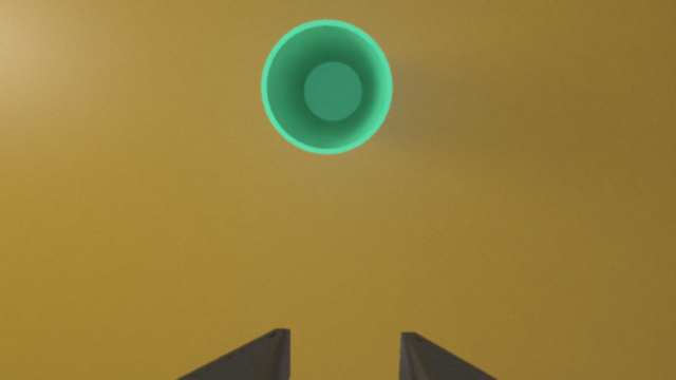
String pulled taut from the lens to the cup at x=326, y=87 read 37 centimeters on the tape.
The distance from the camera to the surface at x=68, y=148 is 38.9 centimeters.
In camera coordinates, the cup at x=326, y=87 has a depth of 37 centimeters.
